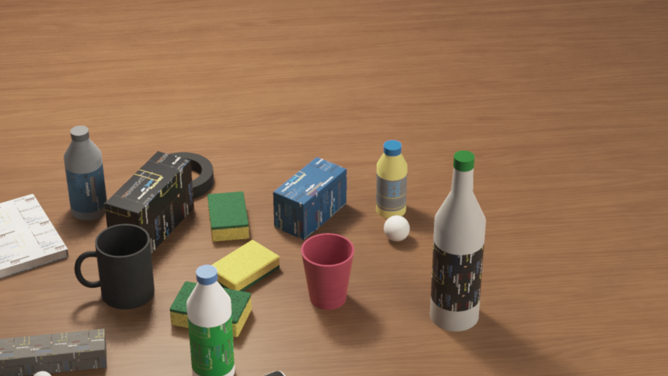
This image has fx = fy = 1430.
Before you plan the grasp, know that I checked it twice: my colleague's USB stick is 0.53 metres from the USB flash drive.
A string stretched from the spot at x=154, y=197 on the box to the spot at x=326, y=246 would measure 0.3 metres.
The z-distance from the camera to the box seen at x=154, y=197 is 2.32 metres.
